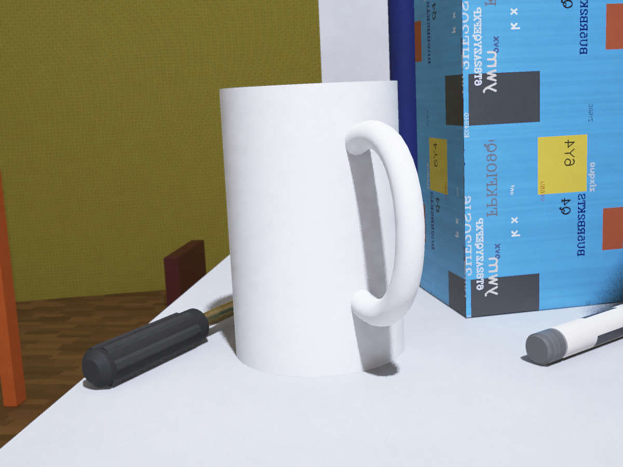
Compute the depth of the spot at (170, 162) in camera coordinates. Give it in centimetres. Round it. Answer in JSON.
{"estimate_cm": 310}
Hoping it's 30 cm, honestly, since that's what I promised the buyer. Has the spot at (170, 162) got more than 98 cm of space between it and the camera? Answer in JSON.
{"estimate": true}
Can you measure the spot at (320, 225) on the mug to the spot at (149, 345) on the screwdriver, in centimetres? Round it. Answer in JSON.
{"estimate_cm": 8}
